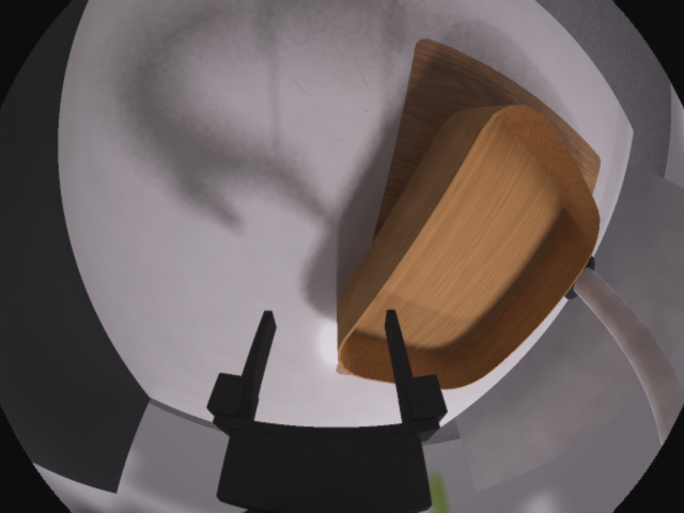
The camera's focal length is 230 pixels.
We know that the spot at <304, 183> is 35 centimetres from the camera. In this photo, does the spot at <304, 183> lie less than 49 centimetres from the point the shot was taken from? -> Yes.
